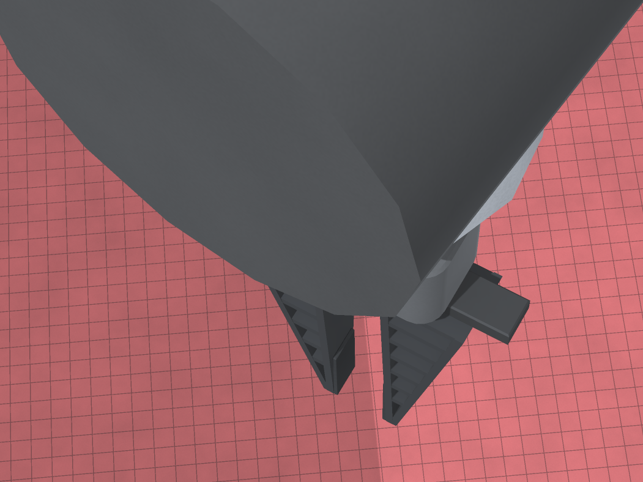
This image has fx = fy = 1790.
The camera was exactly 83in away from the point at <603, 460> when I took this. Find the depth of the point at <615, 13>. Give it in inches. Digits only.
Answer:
17.3
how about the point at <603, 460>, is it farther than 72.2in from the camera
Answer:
Yes.
